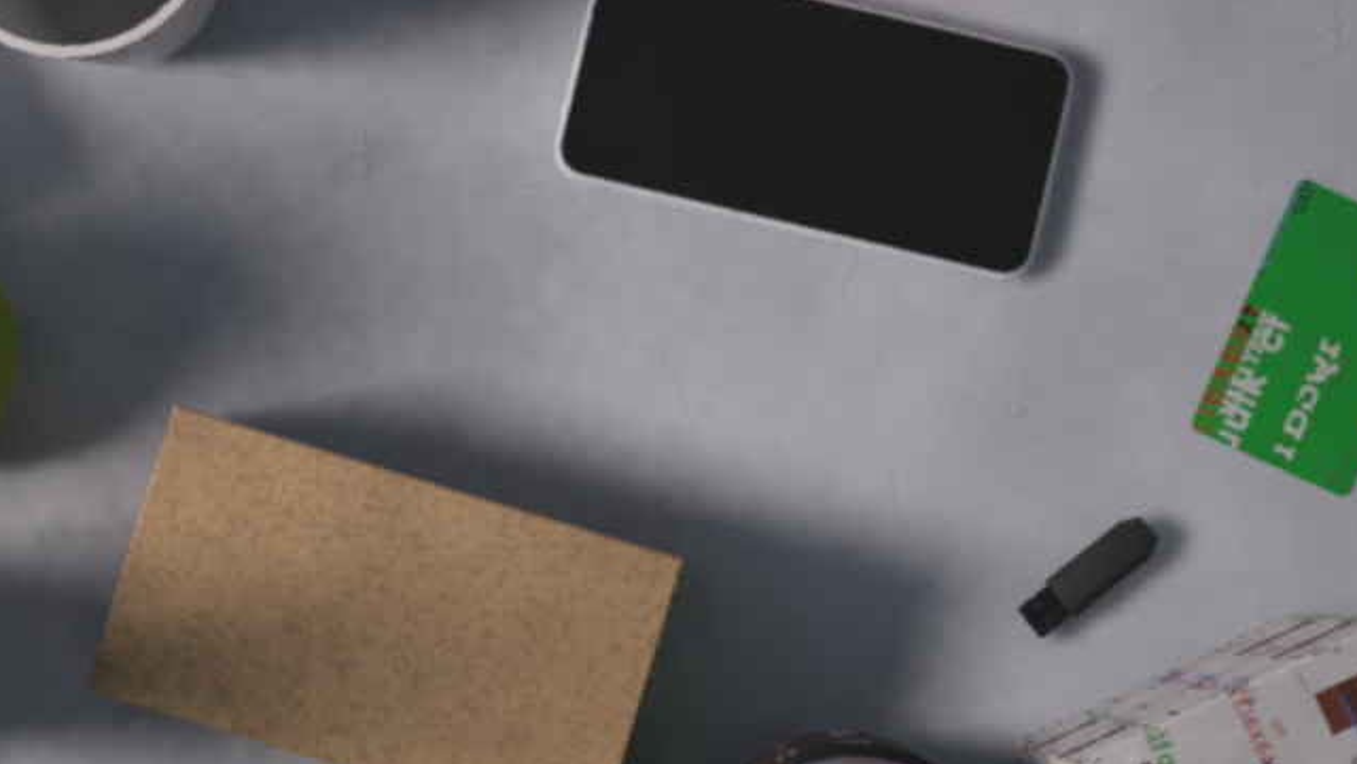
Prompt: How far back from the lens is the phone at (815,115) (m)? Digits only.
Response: 1.136

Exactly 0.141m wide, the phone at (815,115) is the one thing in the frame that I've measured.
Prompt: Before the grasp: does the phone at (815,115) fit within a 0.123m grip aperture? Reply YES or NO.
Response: NO

